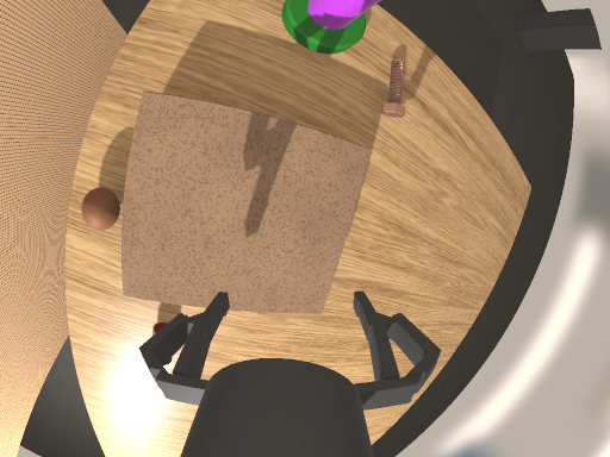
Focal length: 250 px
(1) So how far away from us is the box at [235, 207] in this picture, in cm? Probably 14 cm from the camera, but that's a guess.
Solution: Around 19.1 cm.
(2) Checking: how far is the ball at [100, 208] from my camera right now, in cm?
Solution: Around 16 cm.
